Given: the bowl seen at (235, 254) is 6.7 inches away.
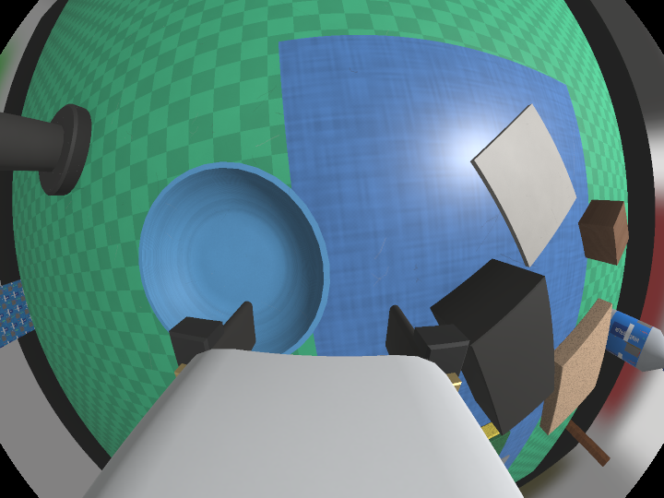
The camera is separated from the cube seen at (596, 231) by 6.2 inches.
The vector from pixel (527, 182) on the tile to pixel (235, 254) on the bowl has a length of 10.5 inches.
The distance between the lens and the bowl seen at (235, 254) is 6.7 inches.
